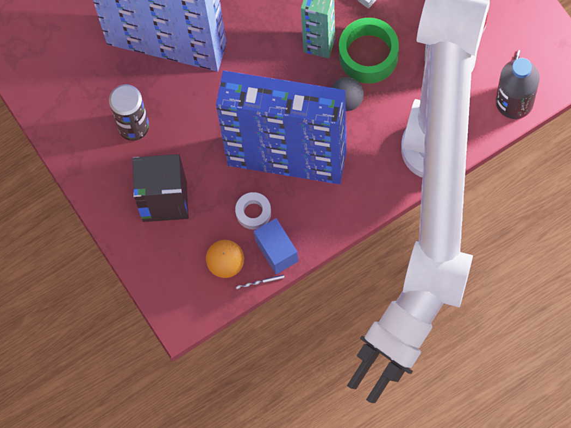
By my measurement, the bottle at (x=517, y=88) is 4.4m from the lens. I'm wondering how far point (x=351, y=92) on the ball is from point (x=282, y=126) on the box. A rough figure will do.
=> Roughly 0.3m.
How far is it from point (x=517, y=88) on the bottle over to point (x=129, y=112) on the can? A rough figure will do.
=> Roughly 0.9m.
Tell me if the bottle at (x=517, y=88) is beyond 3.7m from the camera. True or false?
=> True.
